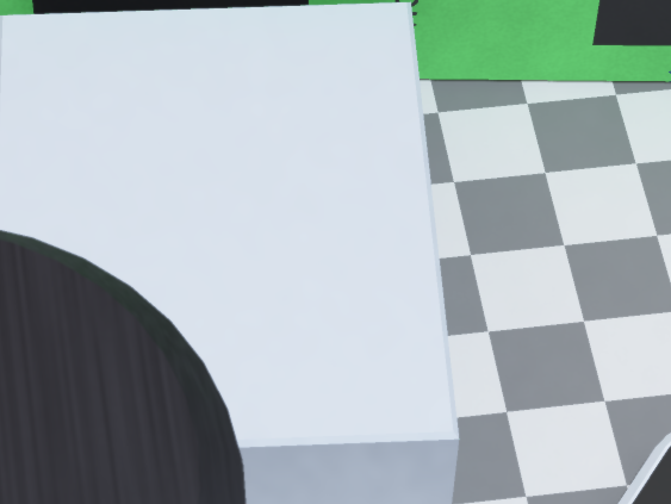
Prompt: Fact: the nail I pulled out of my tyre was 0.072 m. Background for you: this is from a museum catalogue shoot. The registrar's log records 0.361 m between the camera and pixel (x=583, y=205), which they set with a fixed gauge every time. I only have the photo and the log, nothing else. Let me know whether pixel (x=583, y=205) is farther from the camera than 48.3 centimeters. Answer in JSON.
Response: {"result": false}

